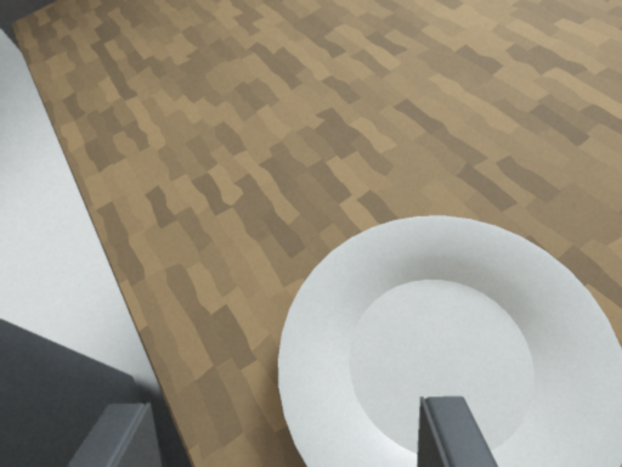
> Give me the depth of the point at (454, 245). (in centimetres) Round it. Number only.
22
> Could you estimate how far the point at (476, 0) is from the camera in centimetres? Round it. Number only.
34
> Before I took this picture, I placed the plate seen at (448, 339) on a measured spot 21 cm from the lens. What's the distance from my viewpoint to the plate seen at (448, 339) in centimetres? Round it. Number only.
21
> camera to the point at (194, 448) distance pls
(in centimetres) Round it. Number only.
21
